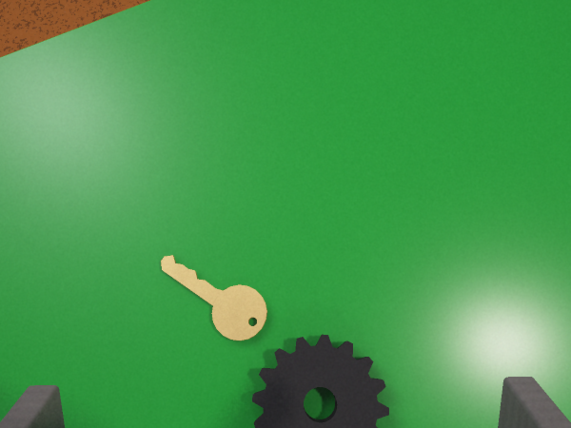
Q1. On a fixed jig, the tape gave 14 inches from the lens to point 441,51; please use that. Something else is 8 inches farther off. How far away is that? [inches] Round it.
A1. 22

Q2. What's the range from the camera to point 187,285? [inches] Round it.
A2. 12

